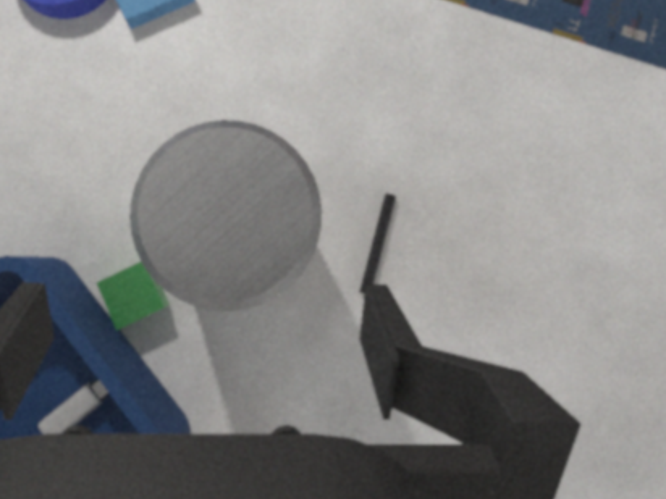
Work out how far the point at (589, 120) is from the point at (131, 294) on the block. 285 mm
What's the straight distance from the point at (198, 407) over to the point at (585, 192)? 256 mm
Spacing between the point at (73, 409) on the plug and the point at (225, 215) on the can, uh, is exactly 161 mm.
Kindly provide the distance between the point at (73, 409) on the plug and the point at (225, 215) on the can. 161 mm
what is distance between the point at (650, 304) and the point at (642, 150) 89 mm
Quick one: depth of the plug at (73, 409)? 276 mm
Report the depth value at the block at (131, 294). 278 mm
